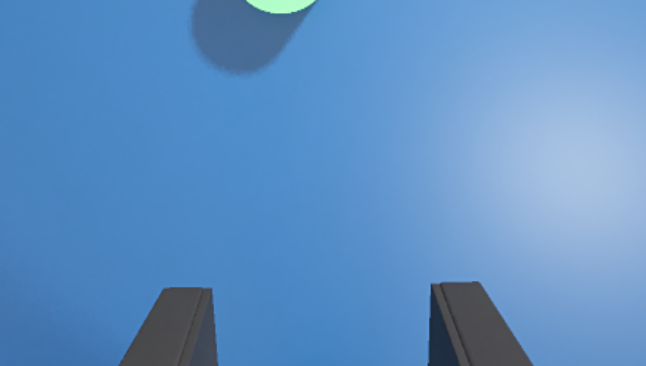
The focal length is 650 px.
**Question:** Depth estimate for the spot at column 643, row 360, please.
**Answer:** 428 millimetres.

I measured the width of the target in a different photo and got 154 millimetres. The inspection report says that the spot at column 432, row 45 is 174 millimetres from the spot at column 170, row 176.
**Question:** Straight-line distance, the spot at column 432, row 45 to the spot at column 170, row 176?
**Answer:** 174 millimetres.

